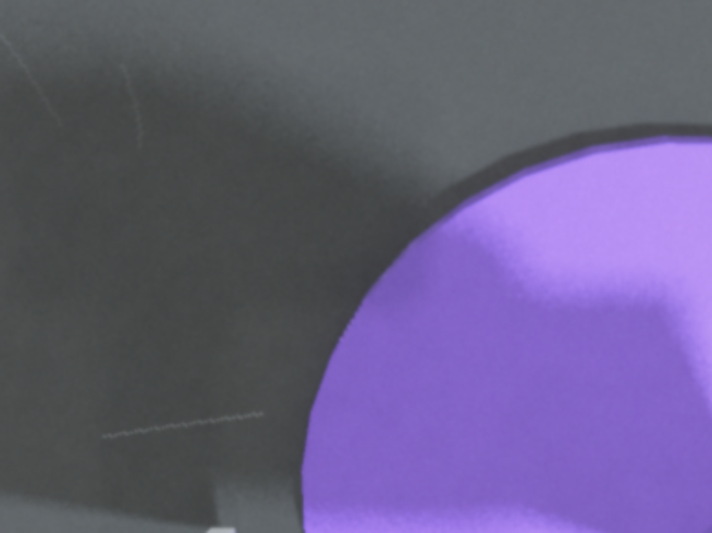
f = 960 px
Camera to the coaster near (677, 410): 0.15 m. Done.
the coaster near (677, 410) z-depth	0.15 m
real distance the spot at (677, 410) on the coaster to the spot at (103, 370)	0.096 m
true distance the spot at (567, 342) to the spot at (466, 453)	0.026 m
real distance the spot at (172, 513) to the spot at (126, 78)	0.077 m
